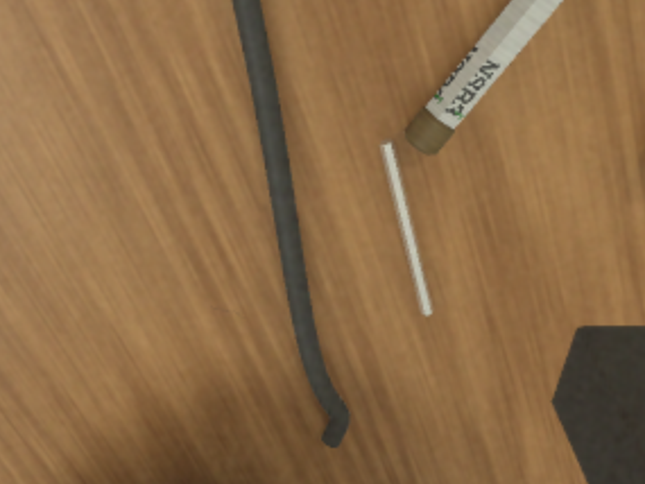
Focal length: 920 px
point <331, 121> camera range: 23 cm
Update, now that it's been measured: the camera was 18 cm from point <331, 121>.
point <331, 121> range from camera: 18 cm
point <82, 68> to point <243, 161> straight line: 4 cm
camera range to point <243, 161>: 18 cm
